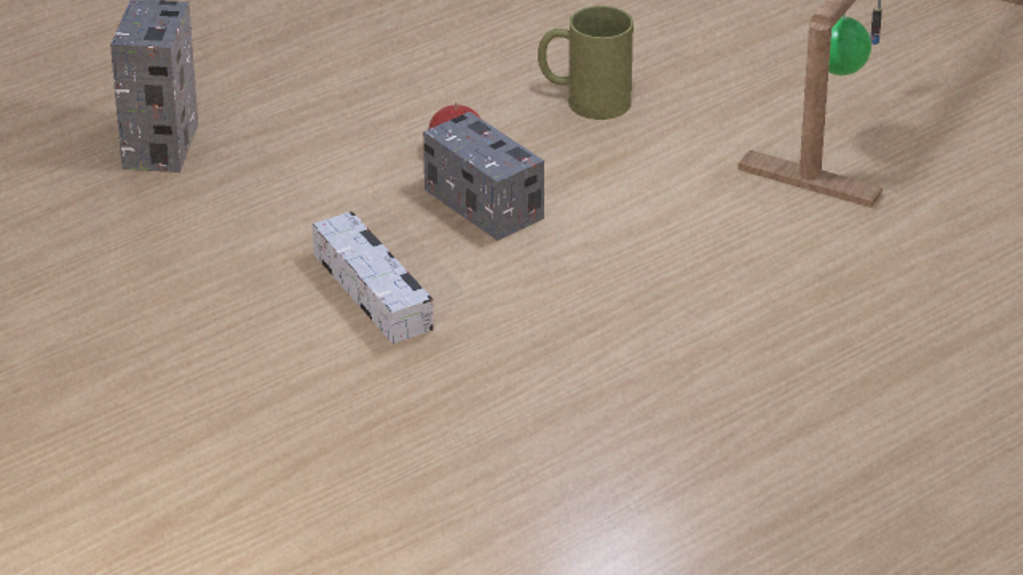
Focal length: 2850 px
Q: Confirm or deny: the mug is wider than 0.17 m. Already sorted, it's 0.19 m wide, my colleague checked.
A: yes
